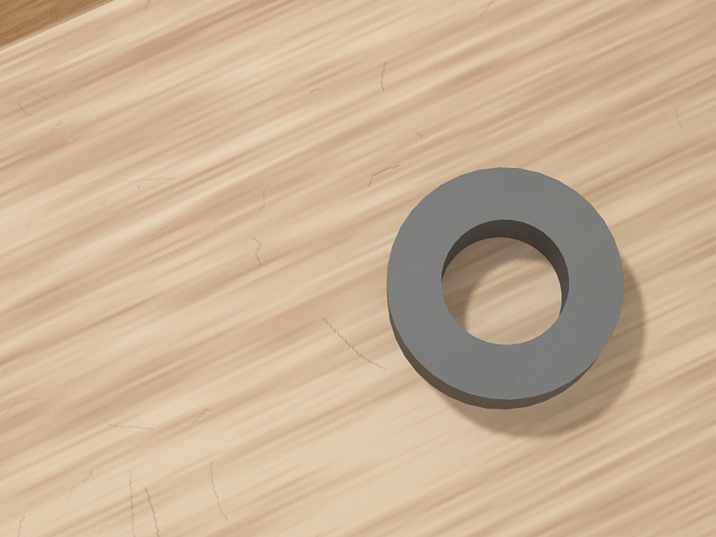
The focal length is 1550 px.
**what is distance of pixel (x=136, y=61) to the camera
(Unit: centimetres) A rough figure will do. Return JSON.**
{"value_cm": 42}

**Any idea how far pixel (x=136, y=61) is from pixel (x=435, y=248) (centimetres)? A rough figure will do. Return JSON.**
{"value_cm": 10}

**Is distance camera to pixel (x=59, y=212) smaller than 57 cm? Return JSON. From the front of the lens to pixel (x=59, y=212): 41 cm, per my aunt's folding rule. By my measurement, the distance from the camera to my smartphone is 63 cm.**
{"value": true}

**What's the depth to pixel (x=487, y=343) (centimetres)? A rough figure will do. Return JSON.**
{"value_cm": 38}

